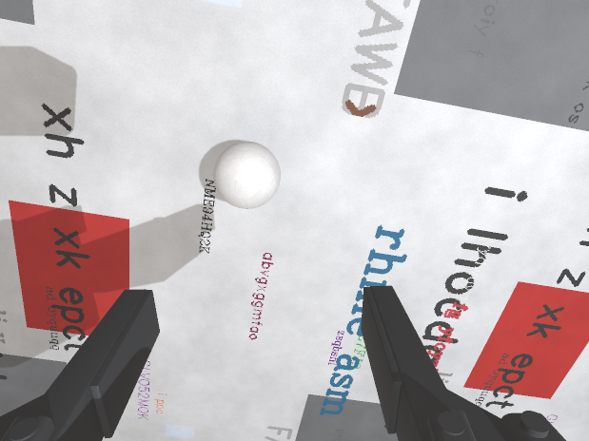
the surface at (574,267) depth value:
31 centimetres.
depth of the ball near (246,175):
23 centimetres.
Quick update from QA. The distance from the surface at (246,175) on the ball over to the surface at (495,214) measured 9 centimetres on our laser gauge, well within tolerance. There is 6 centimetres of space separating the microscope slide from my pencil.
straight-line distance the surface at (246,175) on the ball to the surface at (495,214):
9 centimetres.
